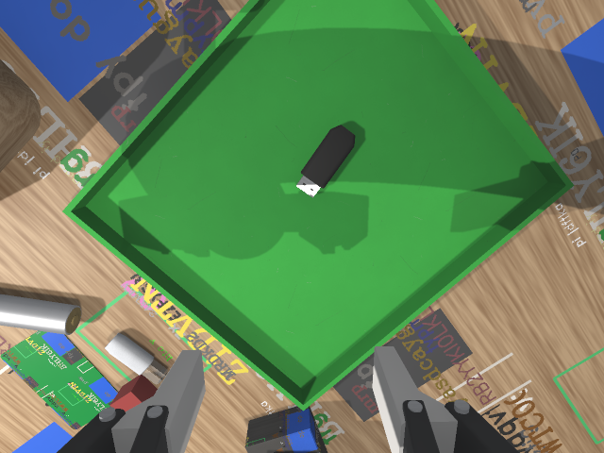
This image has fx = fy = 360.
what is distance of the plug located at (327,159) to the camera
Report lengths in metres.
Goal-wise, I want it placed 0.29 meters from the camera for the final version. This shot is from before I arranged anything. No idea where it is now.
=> 0.23 meters
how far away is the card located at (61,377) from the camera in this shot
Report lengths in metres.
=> 0.28 meters
